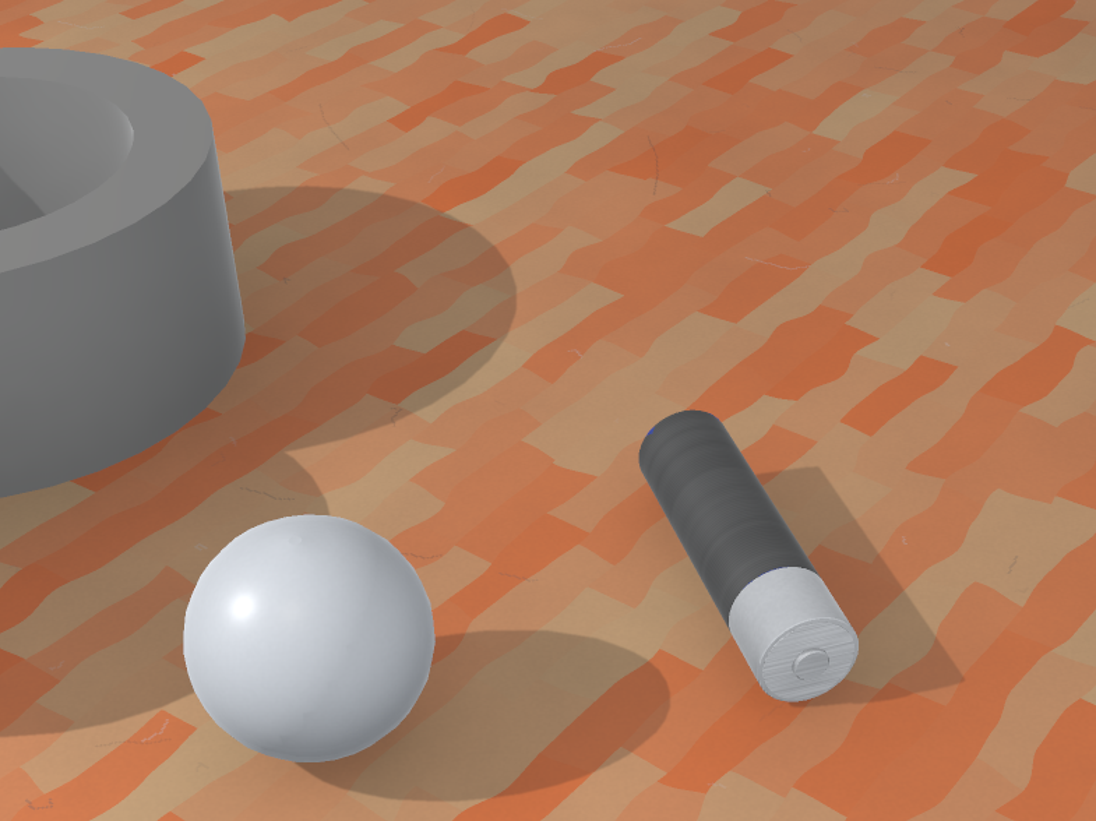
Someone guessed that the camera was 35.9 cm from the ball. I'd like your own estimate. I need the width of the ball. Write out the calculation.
Depth ≈ 28.6 cm
Edge pixels: (183, 638), (434, 638)
Span in pixels = 434 - 183 = 251 px
Focal length ≈ 1830 px
True span = depth · span in pixels / focal length = 28.6 · 251 / 1830 = 3.9 cm
